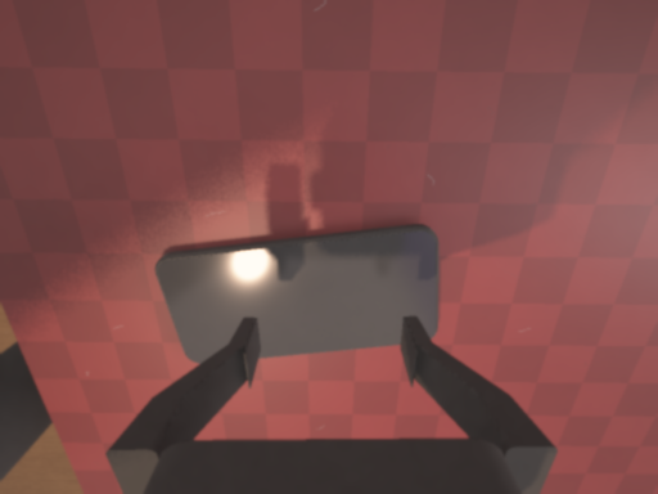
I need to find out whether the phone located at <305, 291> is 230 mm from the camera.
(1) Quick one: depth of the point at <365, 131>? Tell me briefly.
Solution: Around 158 mm.
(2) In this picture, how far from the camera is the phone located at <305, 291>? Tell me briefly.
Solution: The phone located at <305, 291> sits about 182 mm away.
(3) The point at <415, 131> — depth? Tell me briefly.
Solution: Roughly 158 mm from the viewpoint.
